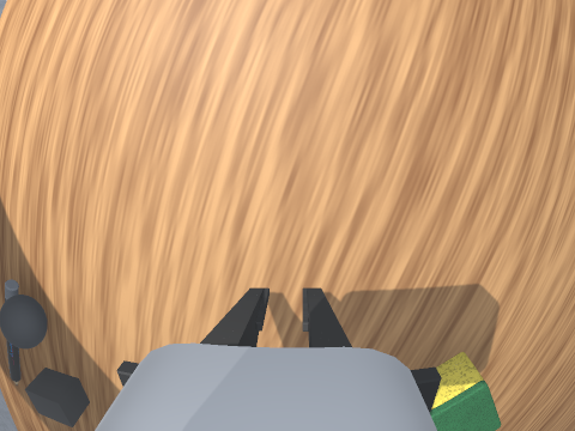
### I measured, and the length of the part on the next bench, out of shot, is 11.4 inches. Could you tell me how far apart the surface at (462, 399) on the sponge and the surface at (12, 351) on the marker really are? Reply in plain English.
About 13.8 inches, straight-line.

